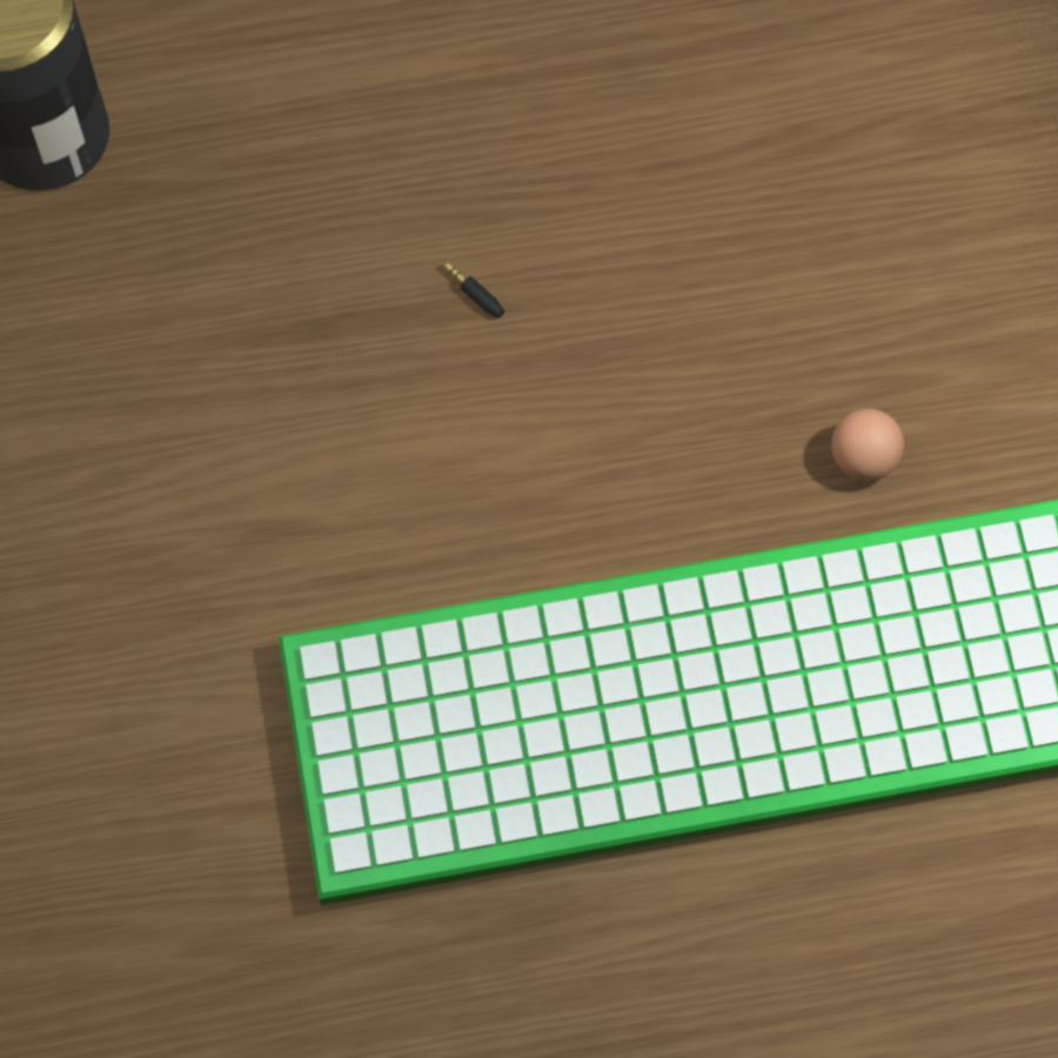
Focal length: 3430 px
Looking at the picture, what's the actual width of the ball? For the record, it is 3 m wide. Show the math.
3 m can't be right, so I'll go by the picture.
Depth ≈ 161.8 cm
Endpoints: (832, 444), (903, 444)
Size in pixels = 903 - 832 = 71 px
Real size = depth × size in pixels / focal length = 161.8 × 71 / 3430 = 3.3 cm
